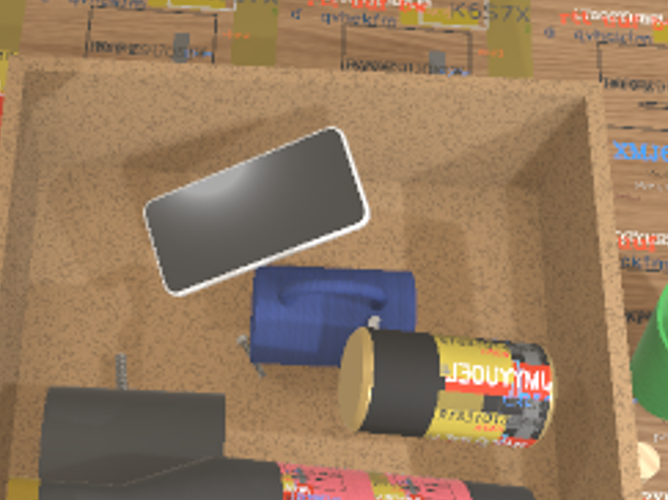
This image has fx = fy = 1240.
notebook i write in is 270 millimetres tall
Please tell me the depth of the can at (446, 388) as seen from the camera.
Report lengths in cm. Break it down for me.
Physical size ≈ 13.0 cm
Endpoints: (339, 377), (553, 396)
Apparent size = √((553 - 339)² + (396 - 377)²) = 215 px
Distance = focal length · physical size / apparent size = 1240 · 13.0 / 215 = 75.0 cm
